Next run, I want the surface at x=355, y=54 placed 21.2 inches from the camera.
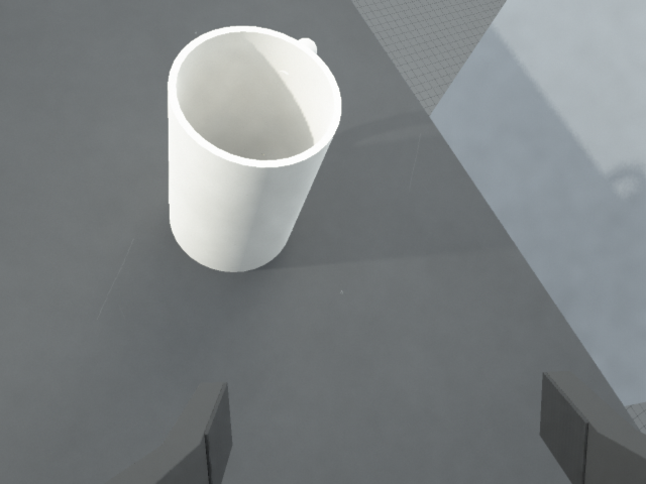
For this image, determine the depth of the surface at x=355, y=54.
16.3 inches.
